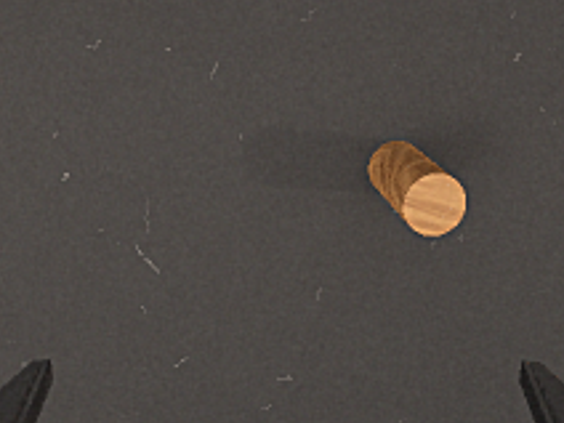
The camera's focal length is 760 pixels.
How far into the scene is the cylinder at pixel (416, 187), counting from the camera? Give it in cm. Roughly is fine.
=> It's about 43 cm away.
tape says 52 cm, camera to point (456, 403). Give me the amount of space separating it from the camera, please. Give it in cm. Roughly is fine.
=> 52 cm.
